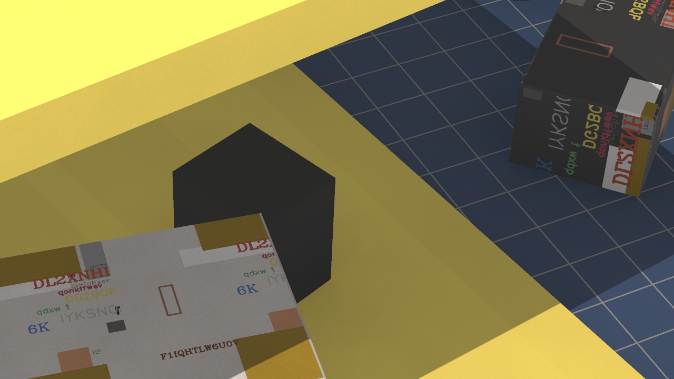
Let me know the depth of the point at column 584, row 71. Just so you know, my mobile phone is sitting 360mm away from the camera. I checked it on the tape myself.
625mm.
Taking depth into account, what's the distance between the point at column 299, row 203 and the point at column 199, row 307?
89mm.
